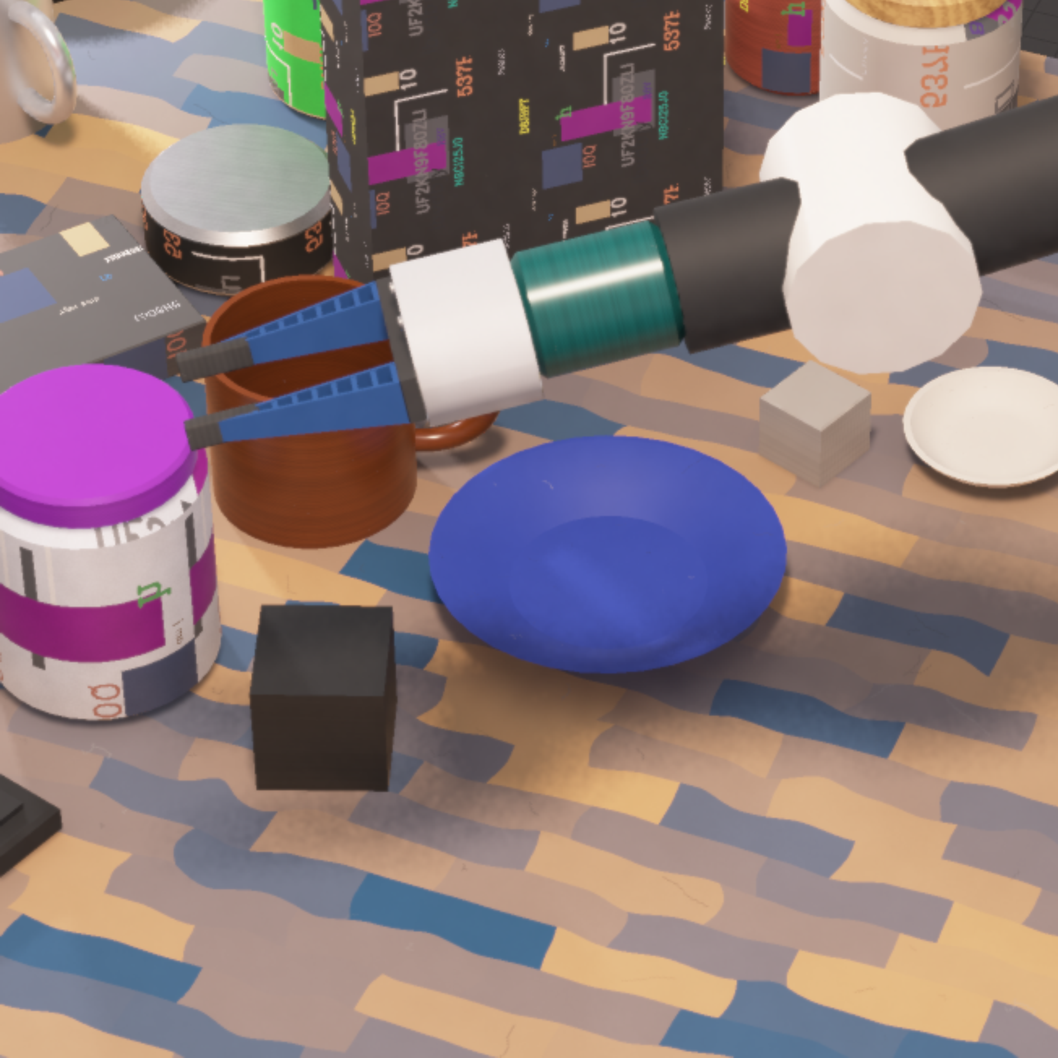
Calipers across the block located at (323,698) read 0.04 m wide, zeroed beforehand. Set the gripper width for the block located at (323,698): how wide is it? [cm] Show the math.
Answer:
Real span = 4.0 cm (given)
Answer: 4.0 cm
